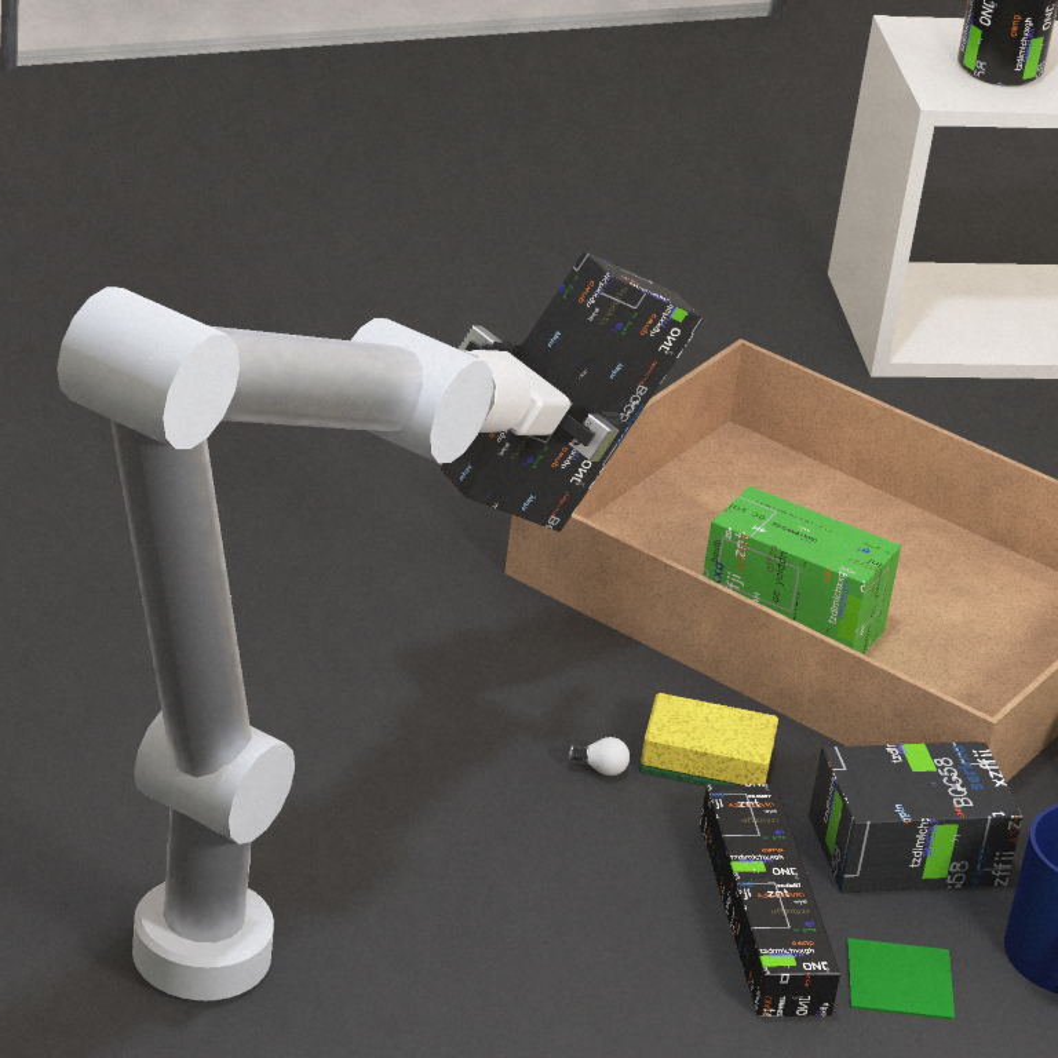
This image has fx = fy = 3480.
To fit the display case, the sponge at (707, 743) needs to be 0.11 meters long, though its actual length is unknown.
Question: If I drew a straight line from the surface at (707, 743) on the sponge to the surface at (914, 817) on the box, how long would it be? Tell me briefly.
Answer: It comes to 0.16 meters.

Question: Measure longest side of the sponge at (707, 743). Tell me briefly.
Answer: My estimate is 0.08 meters.

